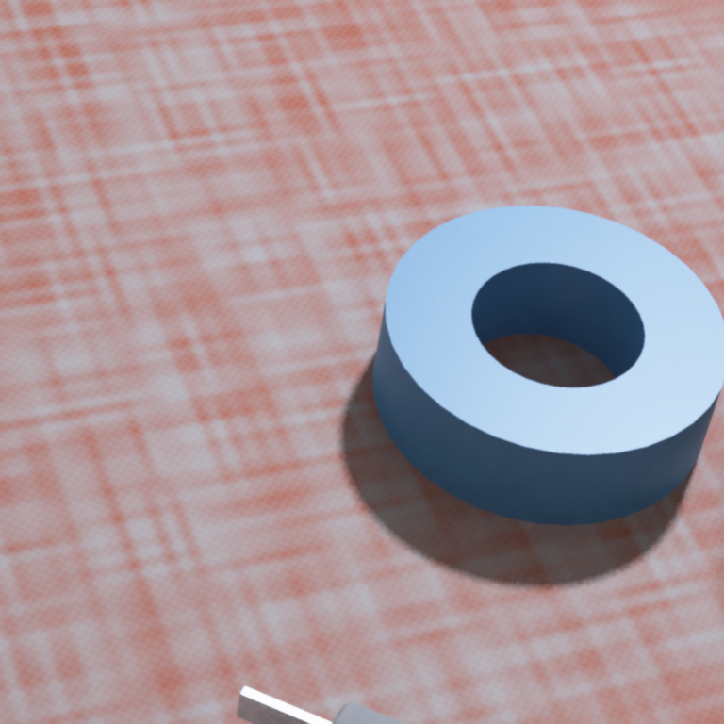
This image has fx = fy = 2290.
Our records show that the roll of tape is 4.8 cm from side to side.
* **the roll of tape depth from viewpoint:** 31 cm.
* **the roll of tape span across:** 4.8 cm.
